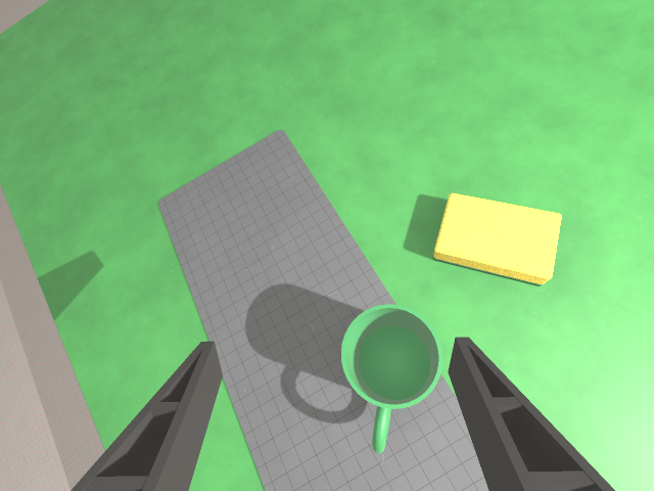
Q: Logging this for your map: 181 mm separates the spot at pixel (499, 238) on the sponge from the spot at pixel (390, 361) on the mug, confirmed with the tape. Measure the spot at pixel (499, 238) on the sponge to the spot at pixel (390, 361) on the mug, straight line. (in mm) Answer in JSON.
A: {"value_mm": 181}
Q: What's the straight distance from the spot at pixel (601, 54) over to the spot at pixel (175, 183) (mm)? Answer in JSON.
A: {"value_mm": 643}
